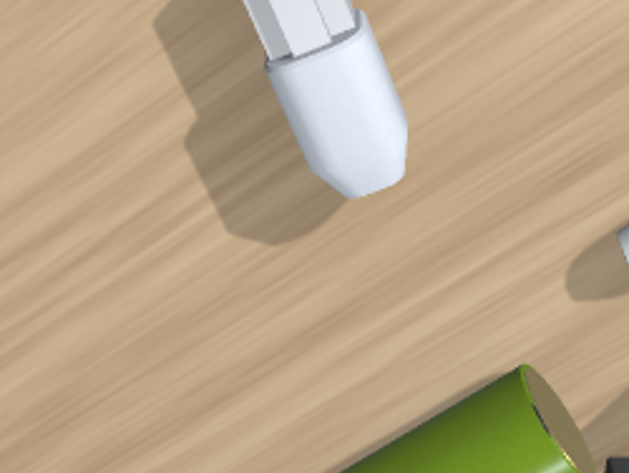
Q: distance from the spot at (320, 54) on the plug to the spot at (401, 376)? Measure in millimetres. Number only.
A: 61
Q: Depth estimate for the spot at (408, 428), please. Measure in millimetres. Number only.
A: 197
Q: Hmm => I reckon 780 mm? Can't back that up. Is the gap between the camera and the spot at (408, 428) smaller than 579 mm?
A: yes
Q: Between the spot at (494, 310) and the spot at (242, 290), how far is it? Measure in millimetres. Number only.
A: 38
